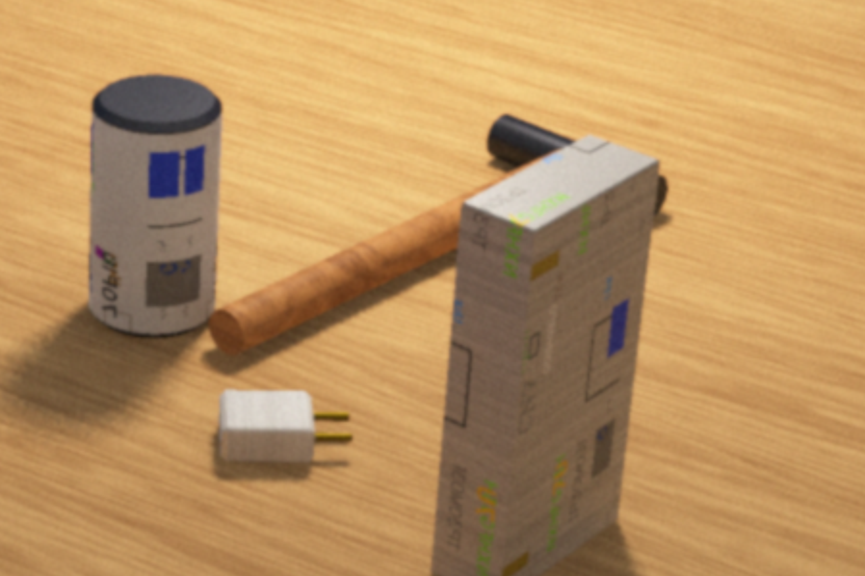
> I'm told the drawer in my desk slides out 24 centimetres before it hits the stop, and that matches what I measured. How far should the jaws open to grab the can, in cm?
Around 6.4cm
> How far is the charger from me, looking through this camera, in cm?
Around 126.8cm
